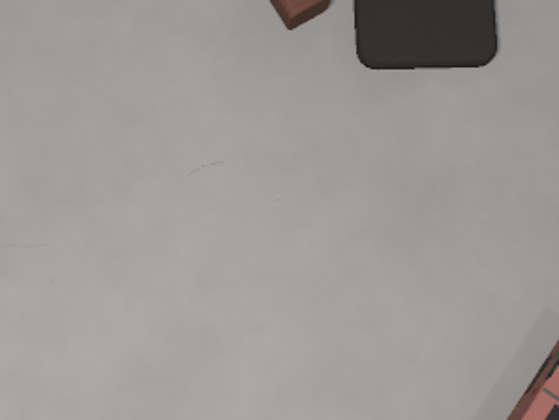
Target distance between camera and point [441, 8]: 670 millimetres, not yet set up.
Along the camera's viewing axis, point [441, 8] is 1097 millimetres out.
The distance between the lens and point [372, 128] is 1087 millimetres.
